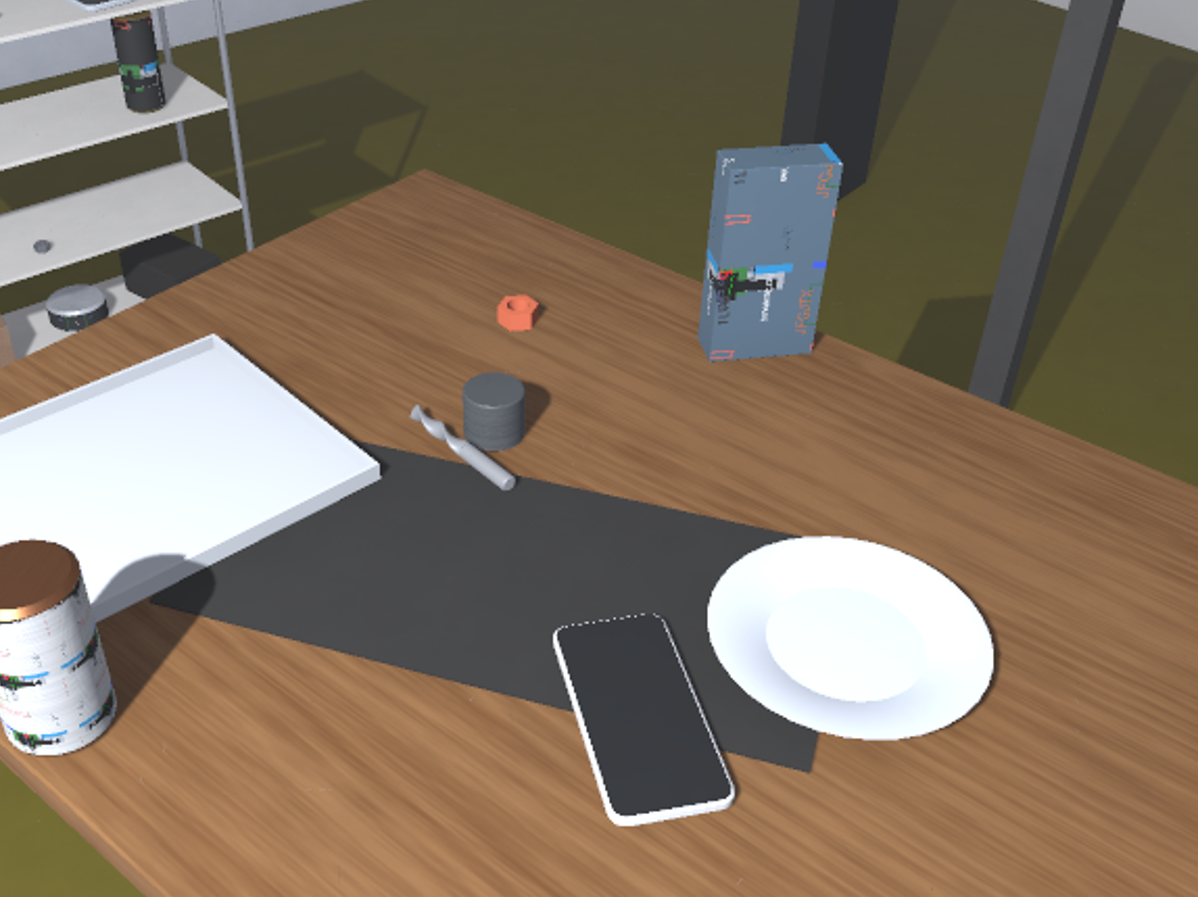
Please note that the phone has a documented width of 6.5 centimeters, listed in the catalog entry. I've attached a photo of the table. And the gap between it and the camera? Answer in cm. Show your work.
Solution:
Physical span: about 6.5 cm (as stated)
Opposite edges: (582, 737), (696, 701)
Span in pixels = sqrt((696 - 582)^2 + (737 - 701)^2) = 120 px
Focal length: about 1320 px
Depth = focal length * physical span / span in pixels = 1320 * 6.5 / 120 = 71.5 cm
